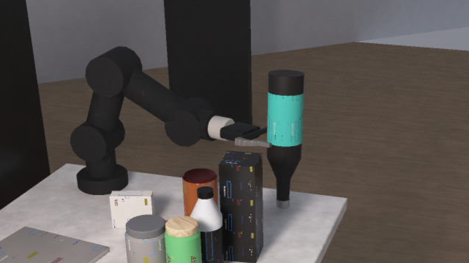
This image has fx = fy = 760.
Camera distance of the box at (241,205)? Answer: 144 cm
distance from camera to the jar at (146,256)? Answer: 133 cm
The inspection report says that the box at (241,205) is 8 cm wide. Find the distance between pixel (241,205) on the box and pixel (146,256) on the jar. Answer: 21 cm
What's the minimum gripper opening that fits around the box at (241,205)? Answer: 8 cm
